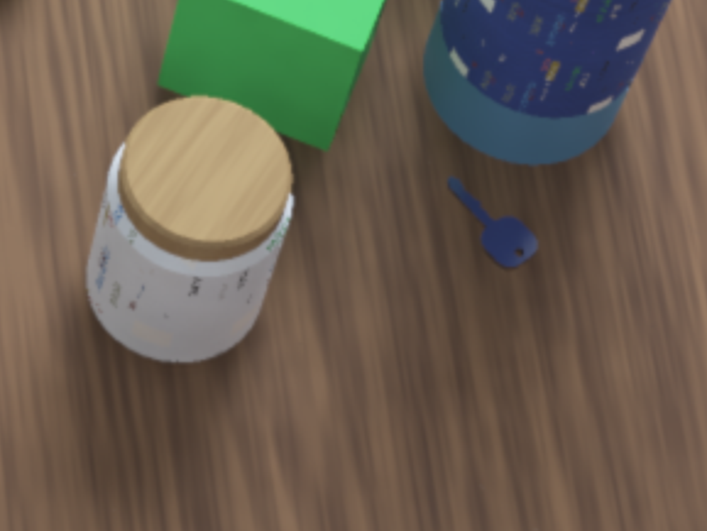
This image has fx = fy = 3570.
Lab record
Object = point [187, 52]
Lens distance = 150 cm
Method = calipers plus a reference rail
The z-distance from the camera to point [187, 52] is 150 cm.
